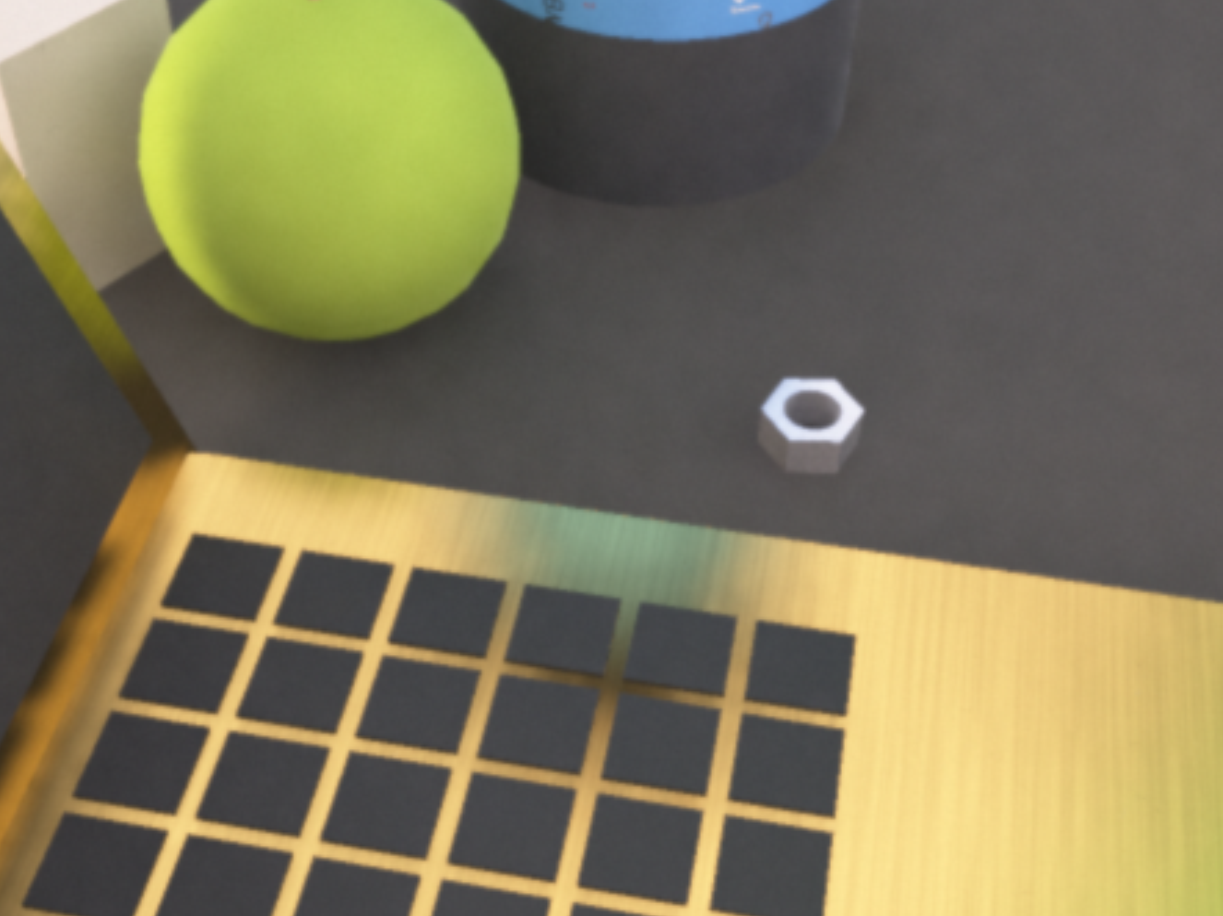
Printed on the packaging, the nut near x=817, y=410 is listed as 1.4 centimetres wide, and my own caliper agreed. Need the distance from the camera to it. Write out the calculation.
True span = 1.4 cm (as stated)
Opposite edges: (759, 426), (859, 426)
Span in pixels = 859 - 759 = 100 px
Focal length ≈ 1760 px
Depth = focal length * true span / span in pixels = 1760 * 1.4 / 100 = 24.6 cm
